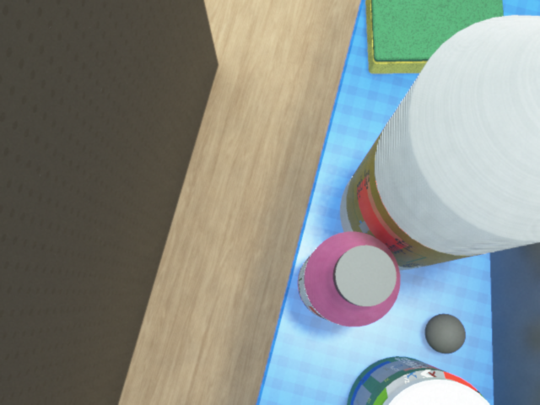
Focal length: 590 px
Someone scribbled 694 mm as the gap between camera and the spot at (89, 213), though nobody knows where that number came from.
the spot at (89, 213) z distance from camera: 769 mm
